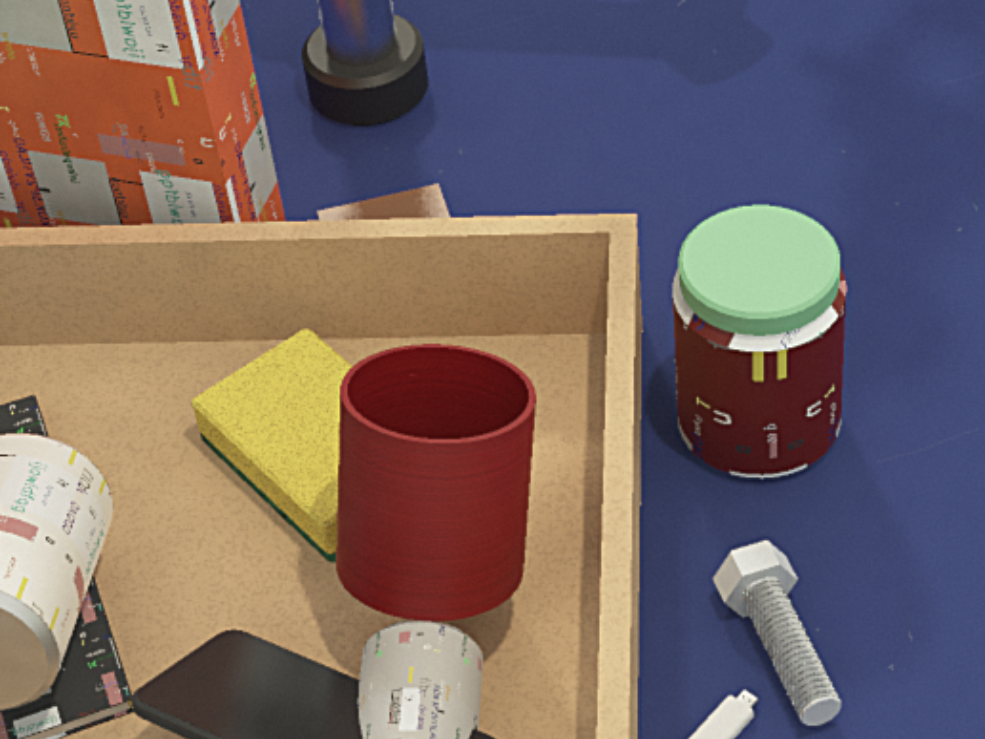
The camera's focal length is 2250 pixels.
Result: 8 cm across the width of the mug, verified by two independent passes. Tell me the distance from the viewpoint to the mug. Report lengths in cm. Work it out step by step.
Physical size = 8.0 cm (given)
Edge pixels: (339, 479), (530, 485)
Size in pixels = √((530 − 339)² + (485 − 479)²) = 191 px
Depth = focal length × physical size ÷ size in pixels = 2250 × 8.0 ÷ 191 = 94.2 cm
